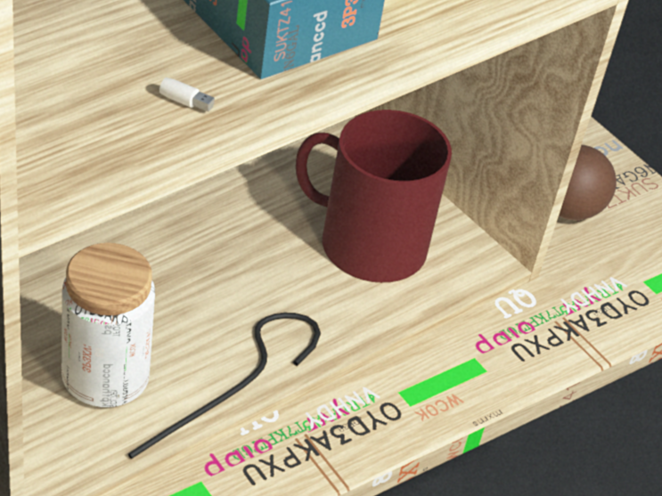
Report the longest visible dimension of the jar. Approx. 5.1 inches
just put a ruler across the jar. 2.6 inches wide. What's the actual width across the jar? 2.6 inches
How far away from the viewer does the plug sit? Approx. 38.2 inches
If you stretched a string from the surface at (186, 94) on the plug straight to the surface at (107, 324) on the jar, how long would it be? Approx. 8.1 inches
